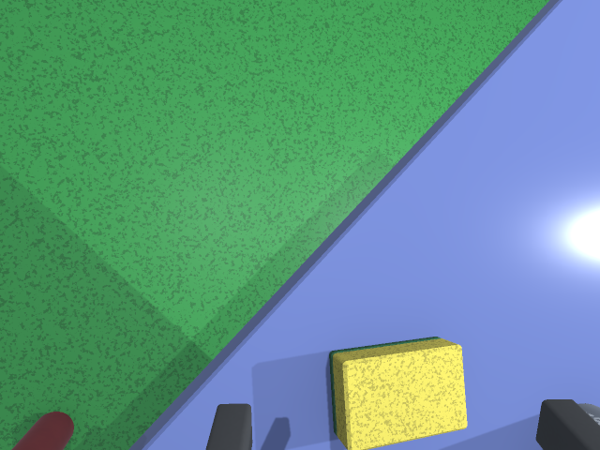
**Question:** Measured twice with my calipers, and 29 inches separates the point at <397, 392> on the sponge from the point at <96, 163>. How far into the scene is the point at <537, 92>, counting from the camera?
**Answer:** 9.4 inches

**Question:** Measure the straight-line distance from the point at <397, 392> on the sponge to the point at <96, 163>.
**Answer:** 29 inches

